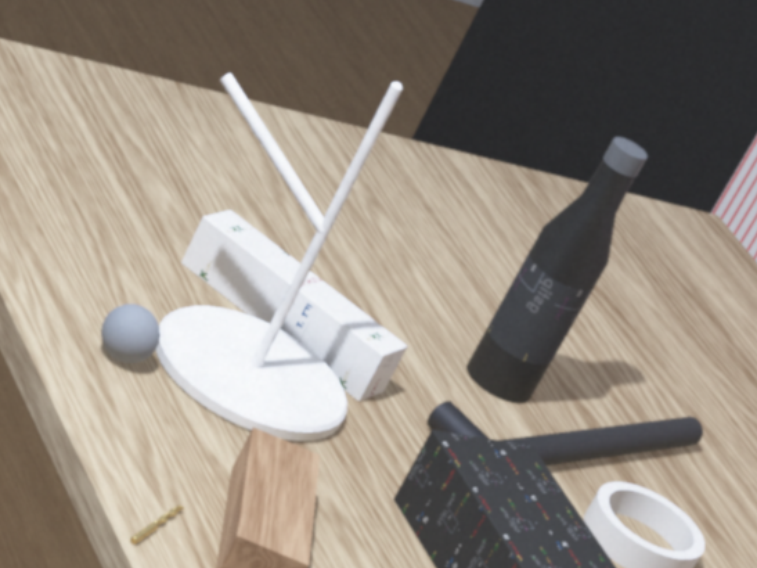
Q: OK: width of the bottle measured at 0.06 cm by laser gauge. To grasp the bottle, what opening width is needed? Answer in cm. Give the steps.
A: 0.06 cm can't be right, so I'll go by the picture.
Distance from the camera ≈ 210.3 cm
Opposite edges: (530, 250), (593, 286)
Size in pixels = √((593 − 530)² + (286 − 250)²) = 73 px
Focal length ≈ 2620 px
True size = distance from the camera × size in pixels / focal length = 210.3 × 73 / 2620 = 5.9 cm
